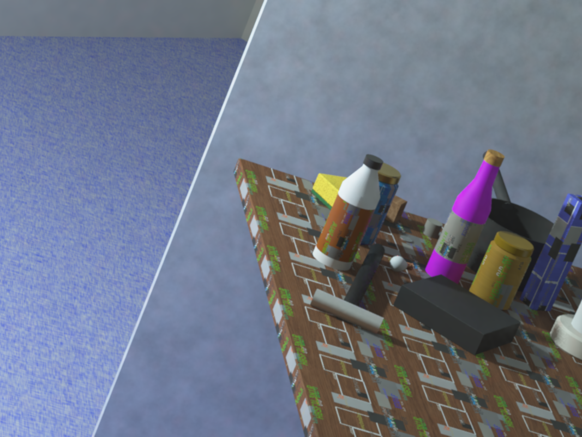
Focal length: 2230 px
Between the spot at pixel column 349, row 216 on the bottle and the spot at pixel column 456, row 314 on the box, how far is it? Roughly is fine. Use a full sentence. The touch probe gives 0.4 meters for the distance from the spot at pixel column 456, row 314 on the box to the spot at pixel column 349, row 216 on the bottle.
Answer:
A string stretched from the spot at pixel column 456, row 314 on the box to the spot at pixel column 349, row 216 on the bottle would measure 0.4 meters.
